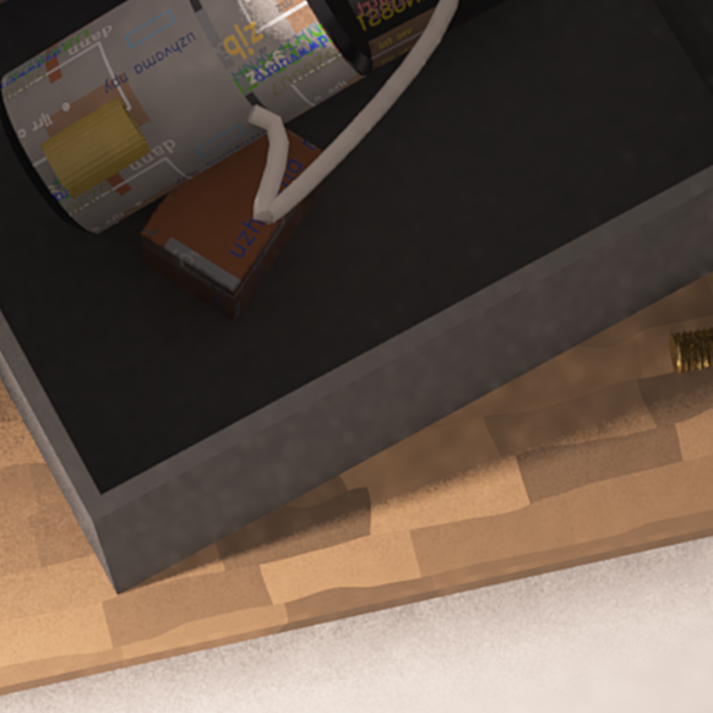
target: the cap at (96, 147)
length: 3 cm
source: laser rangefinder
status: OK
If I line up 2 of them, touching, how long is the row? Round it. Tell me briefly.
Going by the figure you gave, it's 6 cm.
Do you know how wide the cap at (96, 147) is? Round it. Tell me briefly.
The physical width of the cap at (96, 147) comes out to 2 cm.
